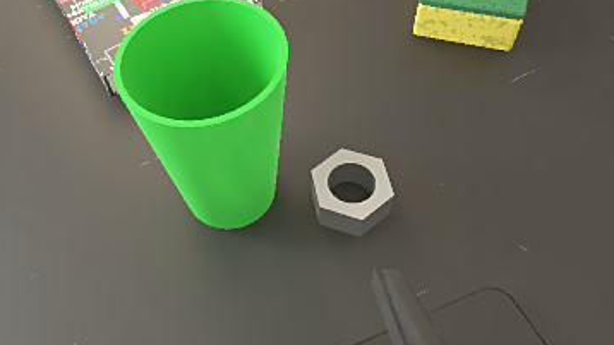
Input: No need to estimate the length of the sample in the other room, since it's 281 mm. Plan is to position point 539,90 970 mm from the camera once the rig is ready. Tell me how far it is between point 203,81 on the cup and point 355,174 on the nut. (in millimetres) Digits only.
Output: 100
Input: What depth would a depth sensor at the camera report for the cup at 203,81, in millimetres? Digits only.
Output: 288
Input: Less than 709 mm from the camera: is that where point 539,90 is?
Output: Yes.
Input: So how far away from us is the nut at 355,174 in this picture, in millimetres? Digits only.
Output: 322
